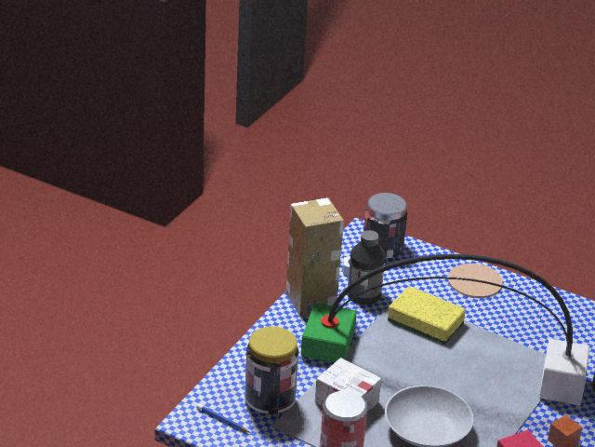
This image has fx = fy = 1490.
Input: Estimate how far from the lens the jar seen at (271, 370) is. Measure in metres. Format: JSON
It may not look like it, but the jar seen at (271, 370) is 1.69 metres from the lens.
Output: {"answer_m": 1.69}
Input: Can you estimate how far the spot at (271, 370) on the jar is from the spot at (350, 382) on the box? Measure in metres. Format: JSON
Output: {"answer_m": 0.1}
